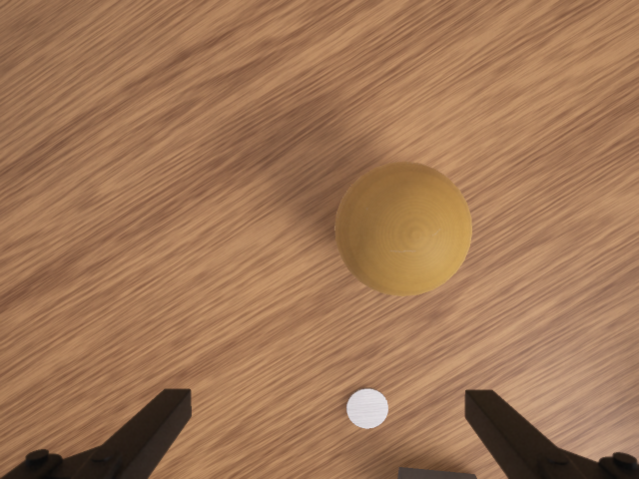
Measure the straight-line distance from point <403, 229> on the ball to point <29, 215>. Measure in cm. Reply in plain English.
~20.8 cm
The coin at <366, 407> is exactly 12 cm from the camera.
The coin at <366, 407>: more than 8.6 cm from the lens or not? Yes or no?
Yes
